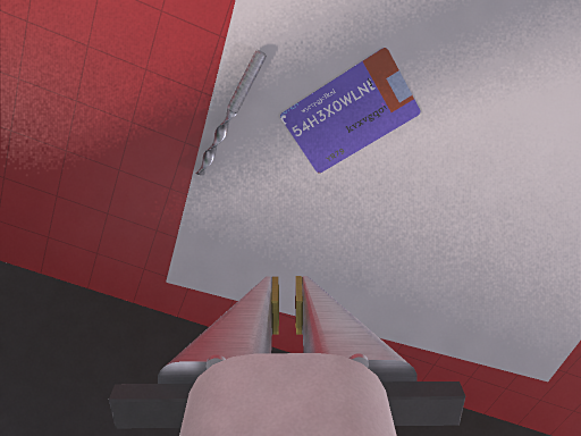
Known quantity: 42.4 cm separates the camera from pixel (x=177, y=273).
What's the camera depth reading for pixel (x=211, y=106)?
35.6 cm.
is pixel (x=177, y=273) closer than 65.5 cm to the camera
yes
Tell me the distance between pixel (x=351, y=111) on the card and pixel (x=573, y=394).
It comes to 38.1 cm.
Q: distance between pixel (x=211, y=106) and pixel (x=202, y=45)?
Straight line: 4.2 cm.
